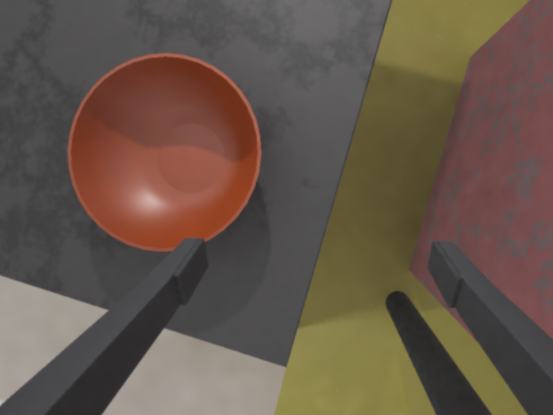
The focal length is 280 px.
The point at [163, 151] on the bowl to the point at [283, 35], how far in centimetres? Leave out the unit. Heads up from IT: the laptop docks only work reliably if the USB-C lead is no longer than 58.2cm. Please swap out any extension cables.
18
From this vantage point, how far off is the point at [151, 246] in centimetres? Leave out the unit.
27.9
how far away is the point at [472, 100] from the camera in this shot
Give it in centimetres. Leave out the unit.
79.3
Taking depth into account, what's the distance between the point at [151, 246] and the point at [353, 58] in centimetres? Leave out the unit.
27.2
